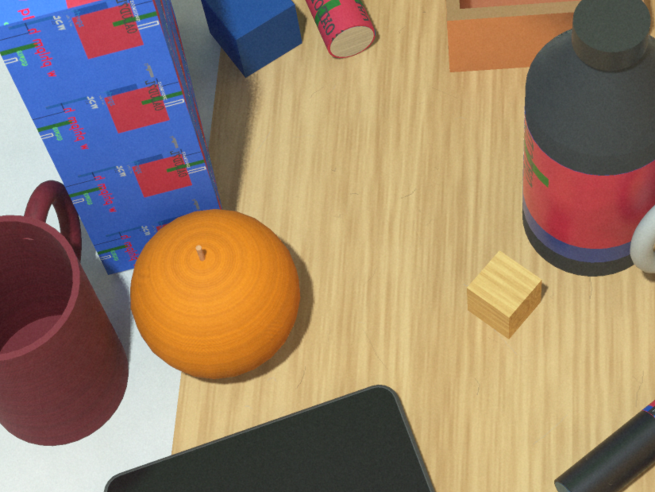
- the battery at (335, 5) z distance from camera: 81.6 centimetres
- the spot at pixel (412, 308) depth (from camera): 76.4 centimetres
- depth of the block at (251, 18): 80.6 centimetres
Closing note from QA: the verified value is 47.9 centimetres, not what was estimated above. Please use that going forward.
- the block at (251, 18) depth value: 47.9 centimetres
